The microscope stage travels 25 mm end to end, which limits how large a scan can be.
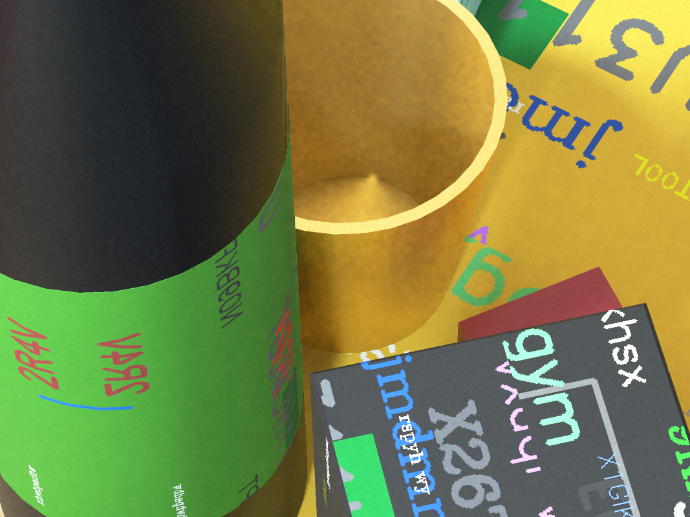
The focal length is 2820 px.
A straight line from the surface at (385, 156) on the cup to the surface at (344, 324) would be 55 mm long.
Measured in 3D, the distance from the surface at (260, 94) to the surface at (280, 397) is 117 mm.
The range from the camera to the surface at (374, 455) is 474 mm.
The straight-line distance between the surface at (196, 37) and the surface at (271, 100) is 31 mm.
